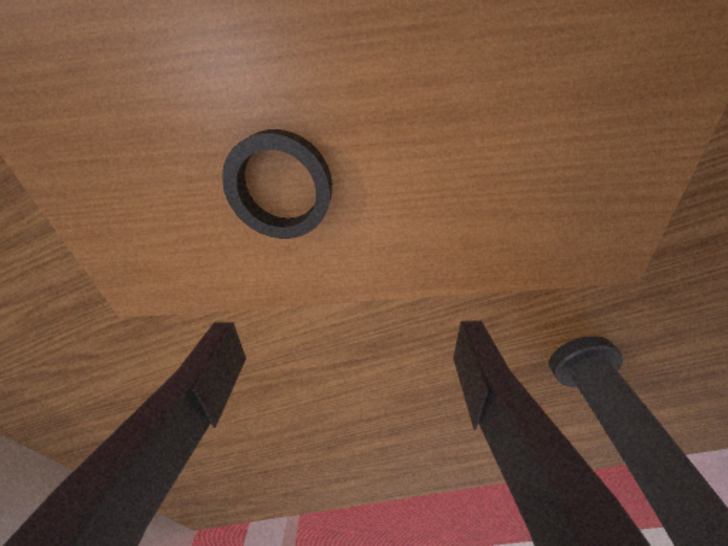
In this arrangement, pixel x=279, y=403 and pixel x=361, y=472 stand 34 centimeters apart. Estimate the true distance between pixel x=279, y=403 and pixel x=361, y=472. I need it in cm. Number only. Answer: 34
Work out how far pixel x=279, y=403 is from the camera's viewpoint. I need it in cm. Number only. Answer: 61
